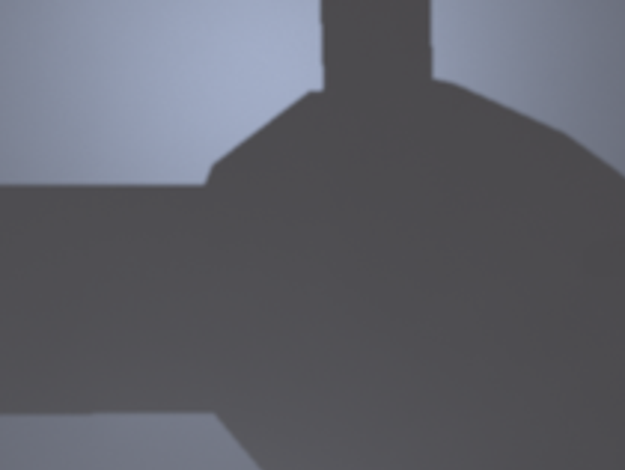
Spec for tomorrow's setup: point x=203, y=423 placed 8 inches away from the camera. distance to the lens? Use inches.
9.1

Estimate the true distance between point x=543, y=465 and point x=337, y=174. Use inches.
2.8

